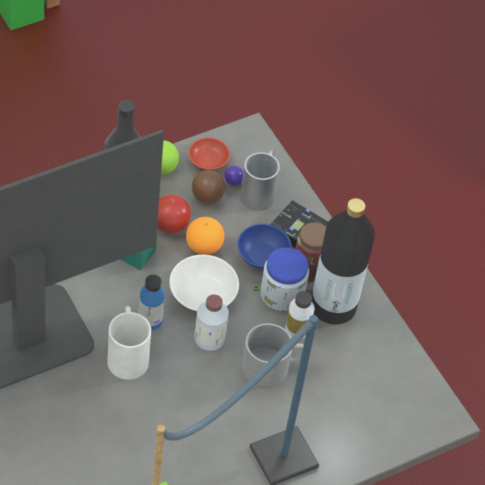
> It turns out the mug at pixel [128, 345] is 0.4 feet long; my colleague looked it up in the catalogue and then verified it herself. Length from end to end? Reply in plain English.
0.4 feet, going by the figure you gave.
